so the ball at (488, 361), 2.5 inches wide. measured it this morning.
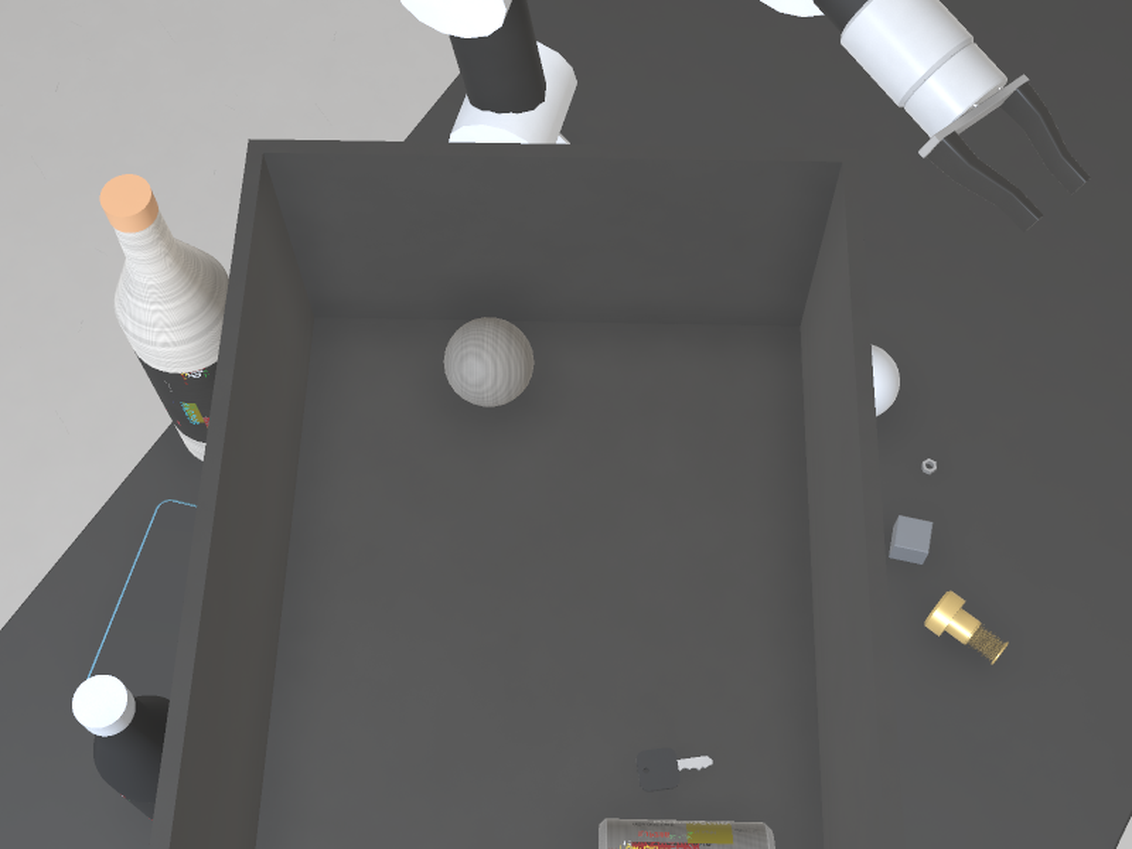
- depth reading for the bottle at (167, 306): 37.9 inches
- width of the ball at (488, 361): 2.5 inches
